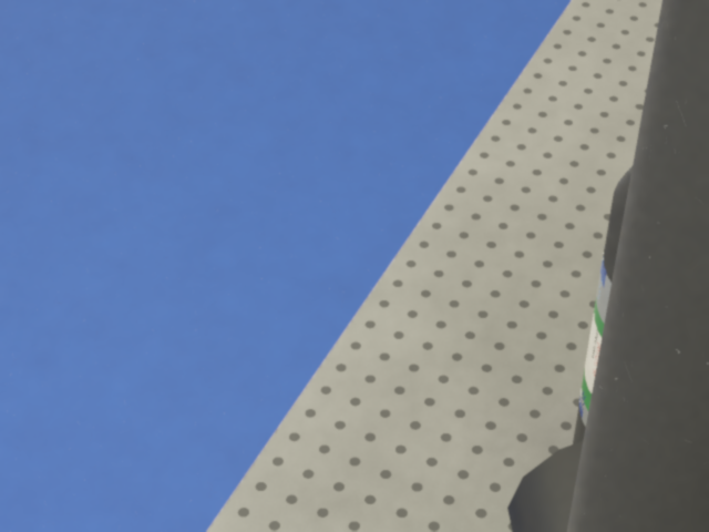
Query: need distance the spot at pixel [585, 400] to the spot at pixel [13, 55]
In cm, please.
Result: 196.6
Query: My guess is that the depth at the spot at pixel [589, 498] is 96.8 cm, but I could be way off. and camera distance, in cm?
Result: 53.2
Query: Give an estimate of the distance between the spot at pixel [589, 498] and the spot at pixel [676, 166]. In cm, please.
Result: 16.3
